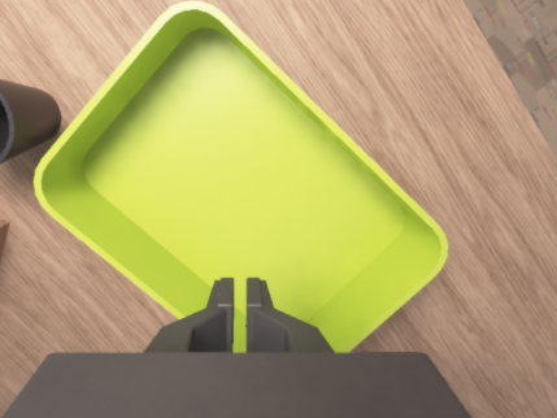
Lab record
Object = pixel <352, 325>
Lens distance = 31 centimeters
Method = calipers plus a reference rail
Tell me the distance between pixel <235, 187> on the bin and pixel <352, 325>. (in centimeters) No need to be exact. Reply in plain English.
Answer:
Straight-line distance, pixel <235, 187> on the bin to pixel <352, 325>: 15 centimeters.
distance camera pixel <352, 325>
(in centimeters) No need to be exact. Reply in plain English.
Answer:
The depth of pixel <352, 325> is 31 centimeters.
